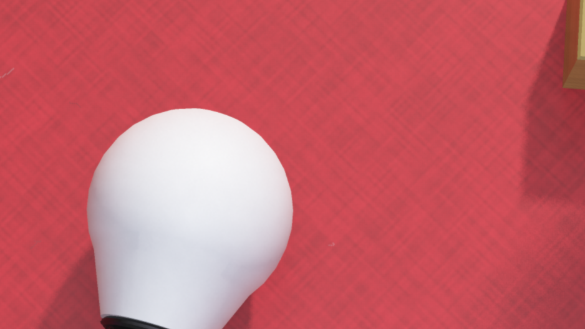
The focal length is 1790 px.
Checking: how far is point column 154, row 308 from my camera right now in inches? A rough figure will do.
16 in

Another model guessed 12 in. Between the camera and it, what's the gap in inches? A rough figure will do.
16 in

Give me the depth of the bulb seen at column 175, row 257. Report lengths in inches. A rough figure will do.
16 in

